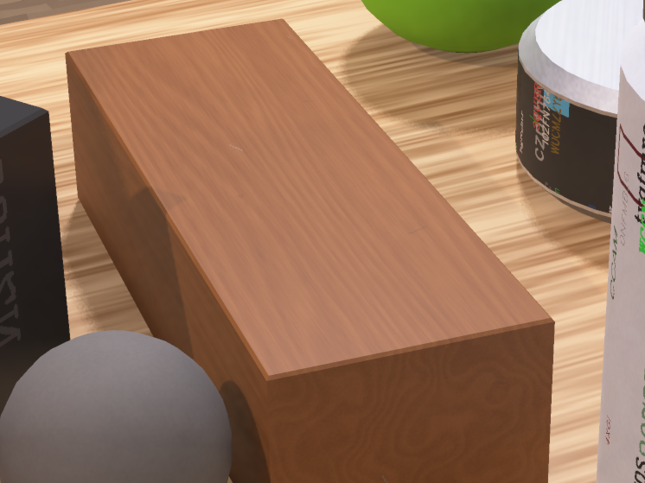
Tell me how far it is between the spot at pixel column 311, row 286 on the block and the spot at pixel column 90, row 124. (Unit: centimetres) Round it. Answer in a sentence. A straight line from the spot at pixel column 311, row 286 on the block to the spot at pixel column 90, row 124 would be 11 cm long.
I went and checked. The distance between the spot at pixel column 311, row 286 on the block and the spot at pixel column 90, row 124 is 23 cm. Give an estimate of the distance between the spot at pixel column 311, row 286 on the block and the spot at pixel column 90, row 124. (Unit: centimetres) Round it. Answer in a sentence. Measured point to point, the spot at pixel column 311, row 286 on the block and the spot at pixel column 90, row 124 are 23 cm apart.
